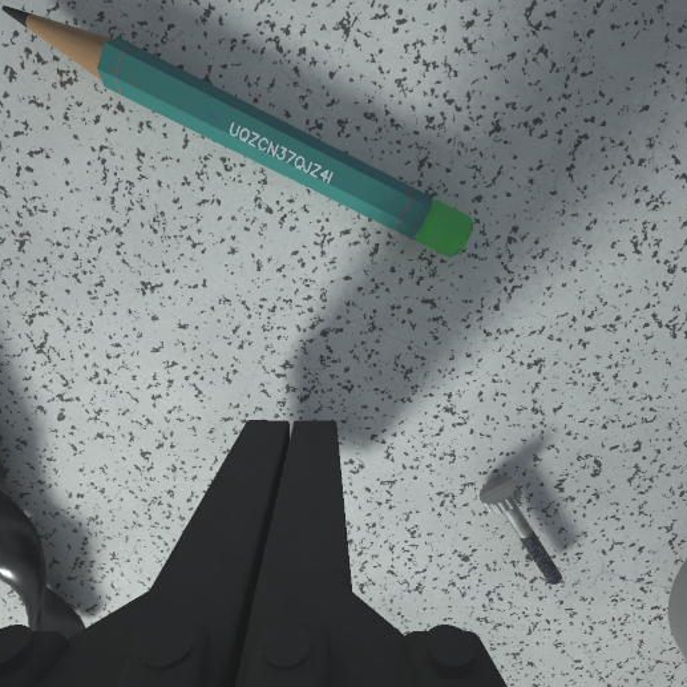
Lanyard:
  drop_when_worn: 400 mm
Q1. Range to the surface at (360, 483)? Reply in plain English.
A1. In camera coordinates, the surface at (360, 483) has a depth of 117 mm.

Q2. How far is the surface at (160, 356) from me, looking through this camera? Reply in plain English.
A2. The range from the camera to the surface at (160, 356) is 108 mm.

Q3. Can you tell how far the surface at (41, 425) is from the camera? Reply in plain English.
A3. The surface at (41, 425) has a depth from the camera of 113 mm.

